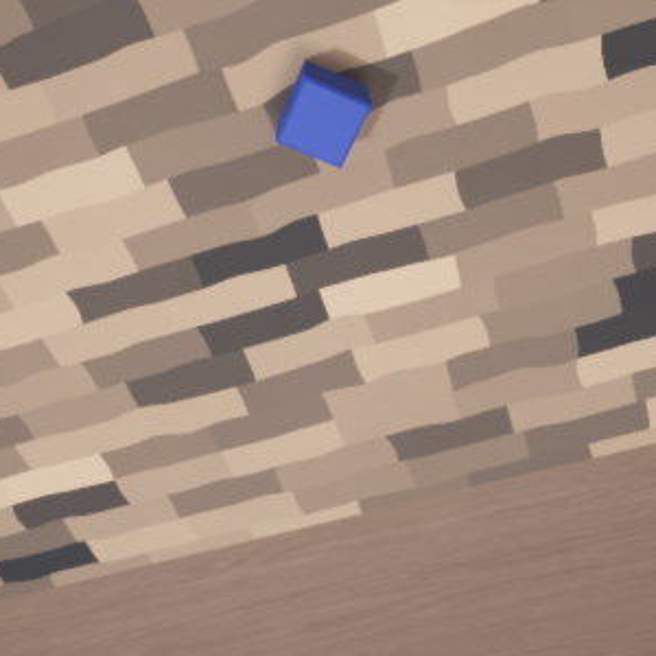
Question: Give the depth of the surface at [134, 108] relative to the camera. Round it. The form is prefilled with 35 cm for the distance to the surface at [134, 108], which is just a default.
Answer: about 28 cm

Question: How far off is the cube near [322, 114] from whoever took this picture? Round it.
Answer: about 26 cm

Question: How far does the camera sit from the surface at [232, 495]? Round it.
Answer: about 39 cm

